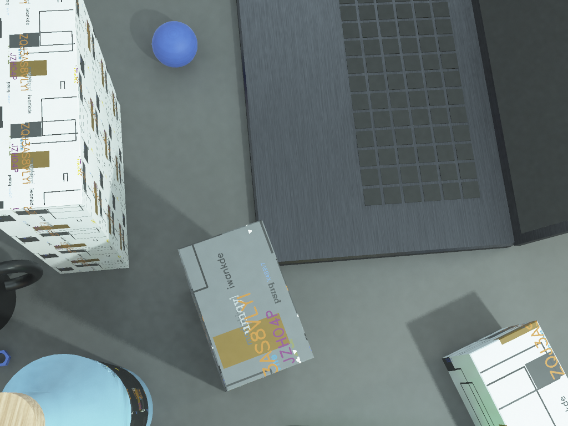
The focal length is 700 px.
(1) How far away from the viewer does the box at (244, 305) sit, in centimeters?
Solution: approximately 45.2 cm
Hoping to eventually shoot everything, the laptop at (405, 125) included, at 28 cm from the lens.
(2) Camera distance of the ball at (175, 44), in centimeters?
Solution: approximately 64.2 cm
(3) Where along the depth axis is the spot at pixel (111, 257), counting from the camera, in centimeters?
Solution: approximately 57.4 cm
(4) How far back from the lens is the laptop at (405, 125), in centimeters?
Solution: approximately 67.2 cm
